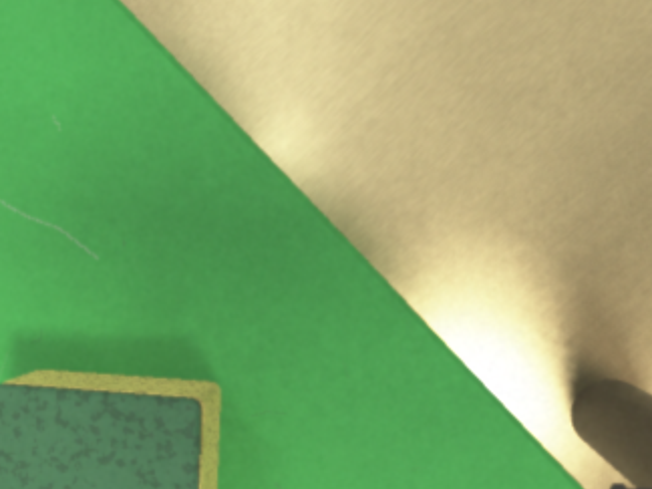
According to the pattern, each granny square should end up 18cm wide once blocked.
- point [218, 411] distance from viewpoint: 25.3cm
